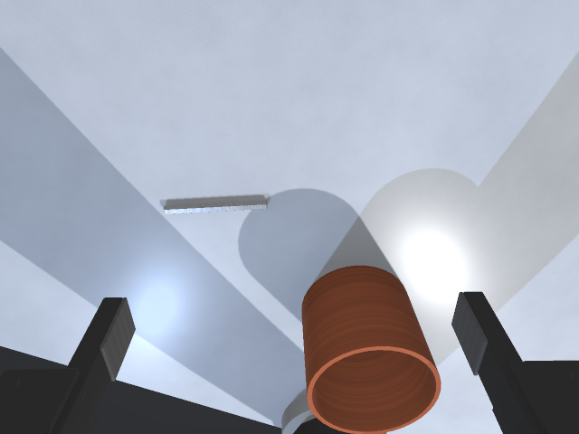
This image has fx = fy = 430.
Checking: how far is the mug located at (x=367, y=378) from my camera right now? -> 31.9 centimeters
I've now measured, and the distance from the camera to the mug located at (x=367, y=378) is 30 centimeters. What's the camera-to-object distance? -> 30 centimeters
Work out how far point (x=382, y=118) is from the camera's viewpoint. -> 24 centimeters
